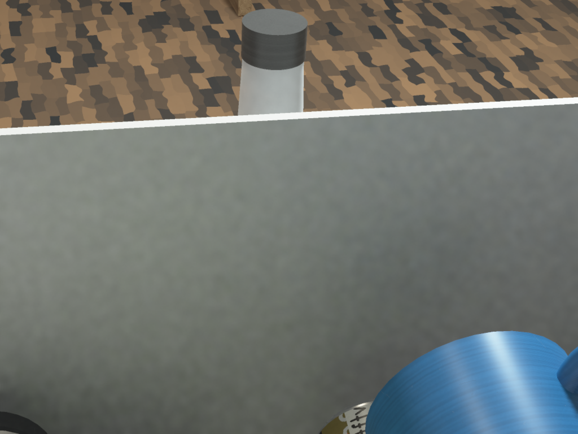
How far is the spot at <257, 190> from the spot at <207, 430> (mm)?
139
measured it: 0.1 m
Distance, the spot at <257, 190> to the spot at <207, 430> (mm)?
100
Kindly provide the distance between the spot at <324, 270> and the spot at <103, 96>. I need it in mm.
1299
